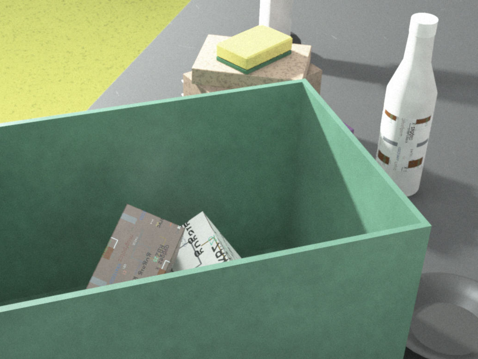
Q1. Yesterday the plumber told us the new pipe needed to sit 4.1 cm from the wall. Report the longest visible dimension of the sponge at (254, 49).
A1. around 9.3 cm

